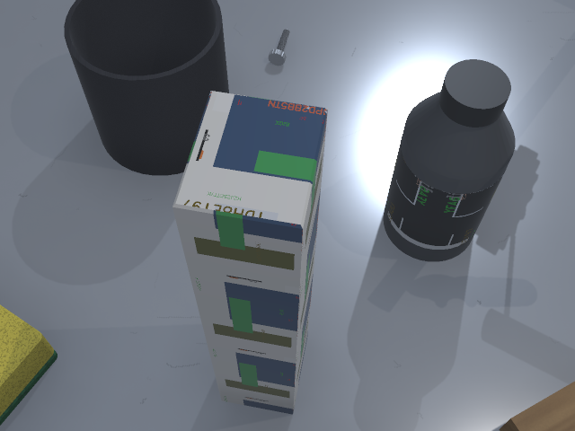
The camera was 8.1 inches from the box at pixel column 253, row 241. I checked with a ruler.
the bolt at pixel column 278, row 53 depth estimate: 18.7 inches
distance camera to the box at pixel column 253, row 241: 8.1 inches
